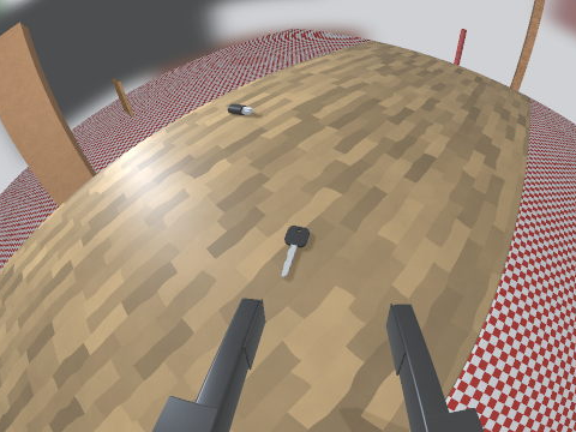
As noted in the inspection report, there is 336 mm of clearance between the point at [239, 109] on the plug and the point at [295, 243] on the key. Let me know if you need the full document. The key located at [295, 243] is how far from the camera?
The depth is 300 mm.

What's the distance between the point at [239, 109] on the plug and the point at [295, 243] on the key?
336 mm

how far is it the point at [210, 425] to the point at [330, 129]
I get 450 mm.

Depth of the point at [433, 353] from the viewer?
That's 202 mm.

